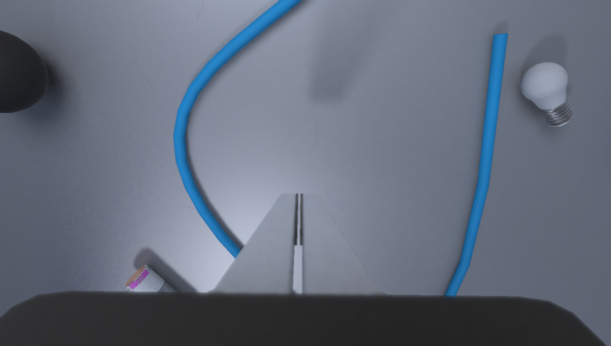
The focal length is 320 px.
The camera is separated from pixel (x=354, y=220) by 21 cm.
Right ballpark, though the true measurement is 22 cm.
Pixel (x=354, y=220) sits 22 cm from the camera.
